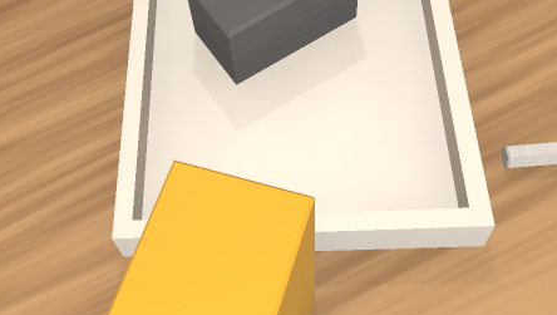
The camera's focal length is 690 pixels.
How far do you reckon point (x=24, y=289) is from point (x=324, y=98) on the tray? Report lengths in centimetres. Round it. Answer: Measured in 3D, the distance from point (x=324, y=98) on the tray to point (x=24, y=289) is 13 cm.
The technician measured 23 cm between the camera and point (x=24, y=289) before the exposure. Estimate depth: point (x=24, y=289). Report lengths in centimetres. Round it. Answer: Point (x=24, y=289) sits 23 cm from the camera.
